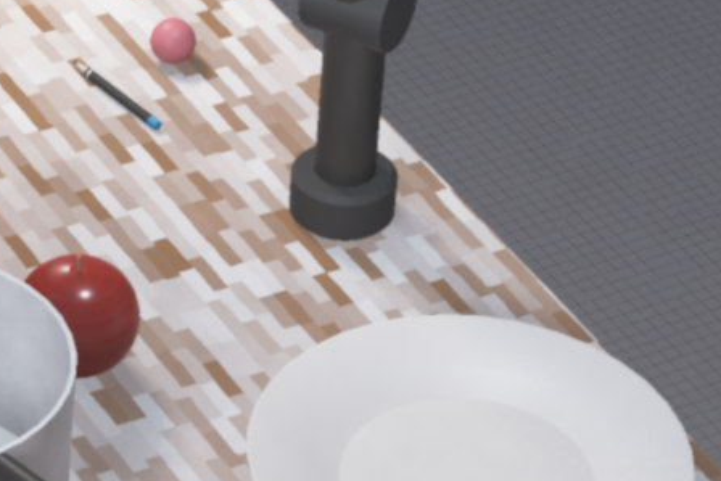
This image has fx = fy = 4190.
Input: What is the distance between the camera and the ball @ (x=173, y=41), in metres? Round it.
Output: 2.8 m
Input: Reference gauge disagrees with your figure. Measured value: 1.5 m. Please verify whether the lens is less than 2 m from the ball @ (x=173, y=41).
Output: Yes
